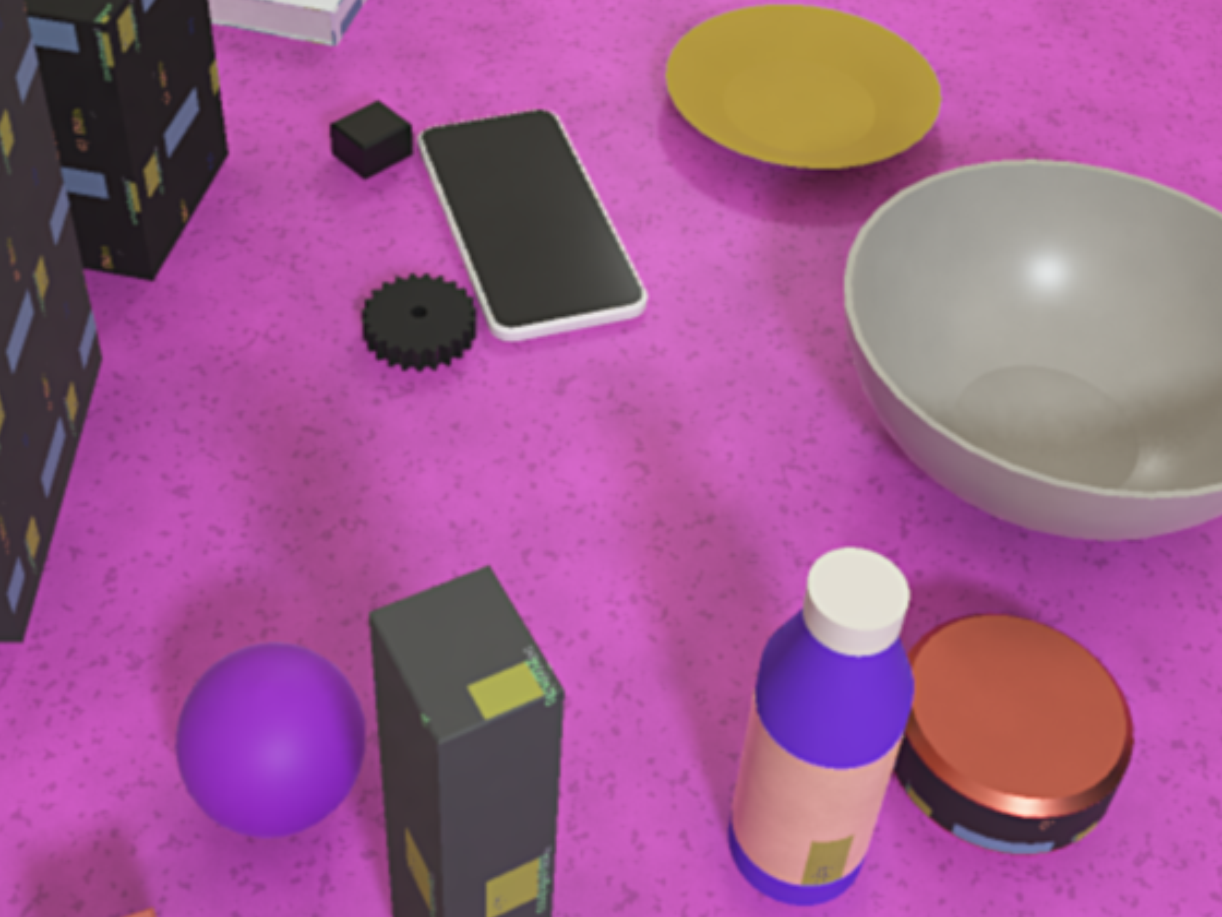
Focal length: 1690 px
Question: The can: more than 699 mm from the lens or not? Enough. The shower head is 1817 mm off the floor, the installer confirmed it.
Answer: no

